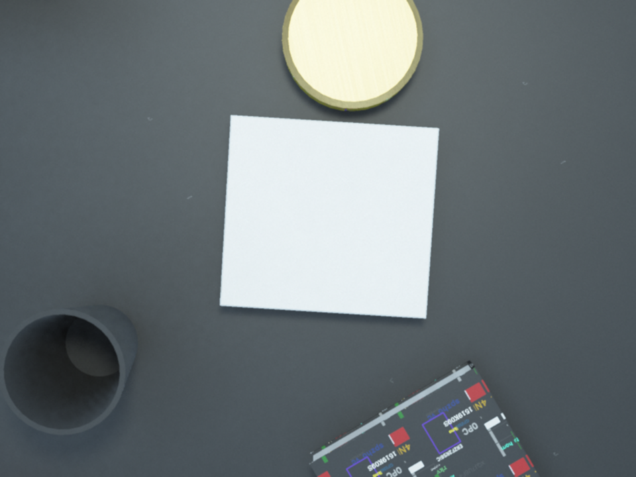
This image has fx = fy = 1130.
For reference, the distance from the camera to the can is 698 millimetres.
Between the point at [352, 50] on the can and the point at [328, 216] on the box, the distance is 105 millimetres.
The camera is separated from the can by 698 millimetres.
